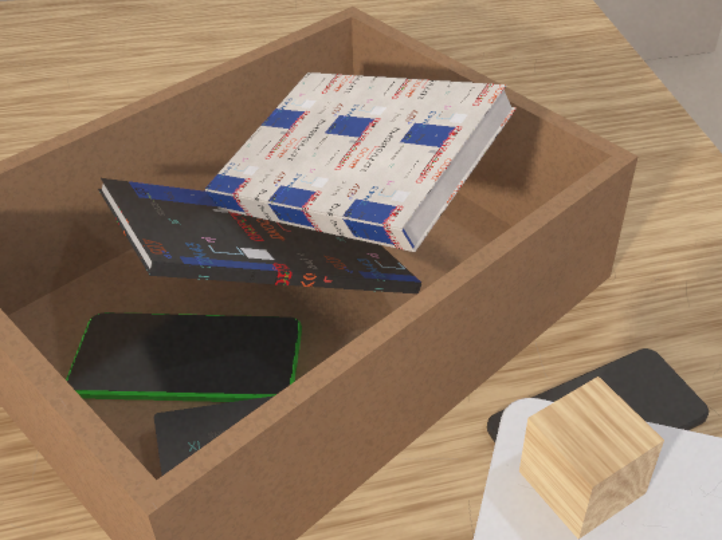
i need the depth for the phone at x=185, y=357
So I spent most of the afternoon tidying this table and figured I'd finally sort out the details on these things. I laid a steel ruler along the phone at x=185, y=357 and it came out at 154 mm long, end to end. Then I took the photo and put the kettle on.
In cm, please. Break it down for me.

Physical size ~ 15.4 cm (from the question)
Edges: (76, 355), (297, 360)
Size in pixels = sqrt((297 - 76)**2 + (360 - 355)**2) = 221 px
Focal length ~ 900 px
Depth = focal length * physical size / size in pixels = 900 * 15.4 / 221 = 62.7 cm
